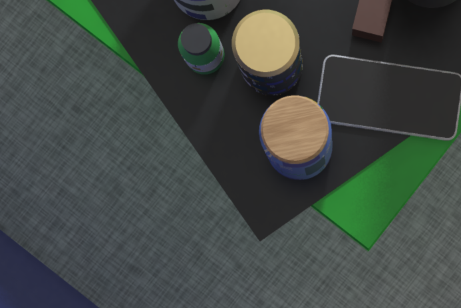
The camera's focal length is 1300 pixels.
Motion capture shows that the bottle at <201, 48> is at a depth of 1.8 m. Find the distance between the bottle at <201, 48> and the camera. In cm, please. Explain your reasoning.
Distance from the camera ~ 180.0 cm (as stated)
There's nothing to calculate: the depth is 180.0 cm.
